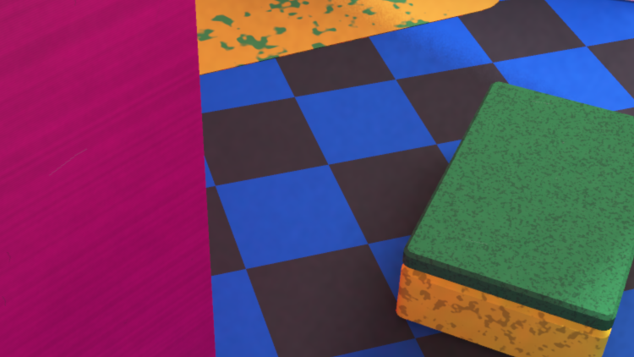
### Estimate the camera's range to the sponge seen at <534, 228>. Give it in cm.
28.6 cm

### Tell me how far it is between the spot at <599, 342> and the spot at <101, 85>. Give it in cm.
16.1 cm

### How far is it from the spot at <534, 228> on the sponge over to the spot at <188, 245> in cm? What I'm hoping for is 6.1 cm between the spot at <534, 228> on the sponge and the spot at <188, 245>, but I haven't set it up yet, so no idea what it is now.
11.9 cm

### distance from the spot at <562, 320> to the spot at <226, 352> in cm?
9.1 cm

